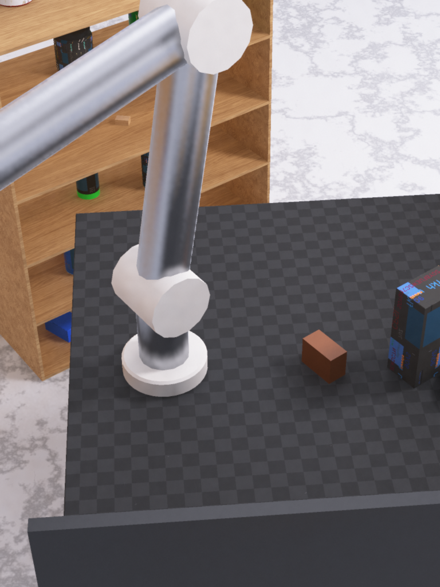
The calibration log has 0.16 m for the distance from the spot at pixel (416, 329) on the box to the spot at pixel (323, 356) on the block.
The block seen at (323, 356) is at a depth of 1.82 m.
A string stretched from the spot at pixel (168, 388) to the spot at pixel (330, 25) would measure 2.71 m.
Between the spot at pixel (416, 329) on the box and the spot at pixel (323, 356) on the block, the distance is 0.16 m.
